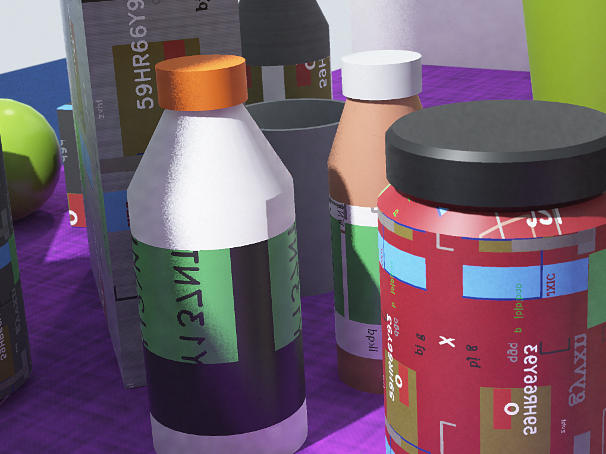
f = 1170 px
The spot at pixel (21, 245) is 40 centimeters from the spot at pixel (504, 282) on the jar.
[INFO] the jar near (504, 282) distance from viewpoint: 26 centimeters
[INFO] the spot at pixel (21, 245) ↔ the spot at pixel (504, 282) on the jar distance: 40 centimeters
